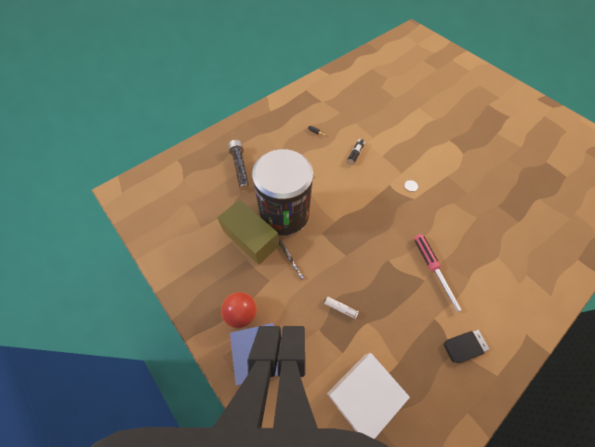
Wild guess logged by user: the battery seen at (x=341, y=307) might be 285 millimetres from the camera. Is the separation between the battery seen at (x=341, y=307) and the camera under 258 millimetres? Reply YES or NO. NO.
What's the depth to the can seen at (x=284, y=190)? 337 millimetres.
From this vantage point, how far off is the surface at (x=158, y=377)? 1127 millimetres.
